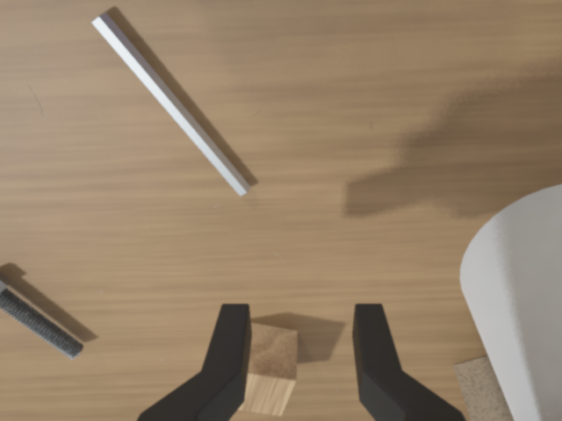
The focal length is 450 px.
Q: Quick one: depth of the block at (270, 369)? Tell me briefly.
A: Depth: 0.188 m.
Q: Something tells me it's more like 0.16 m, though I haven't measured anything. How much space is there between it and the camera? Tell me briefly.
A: The depth is 0.188 m.
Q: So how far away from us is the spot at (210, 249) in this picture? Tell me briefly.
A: 0.183 m, roughly.
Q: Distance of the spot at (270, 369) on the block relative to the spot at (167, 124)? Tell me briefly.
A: About 0.106 m, straight-line.
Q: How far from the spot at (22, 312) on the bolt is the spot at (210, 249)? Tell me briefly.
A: 0.084 m
